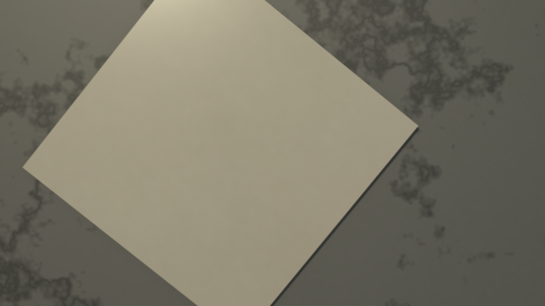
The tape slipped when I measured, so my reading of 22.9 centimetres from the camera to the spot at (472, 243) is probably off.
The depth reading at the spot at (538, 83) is 27.4 centimetres.
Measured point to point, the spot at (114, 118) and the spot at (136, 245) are 5 centimetres apart.
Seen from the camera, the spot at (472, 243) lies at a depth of 27.8 centimetres.
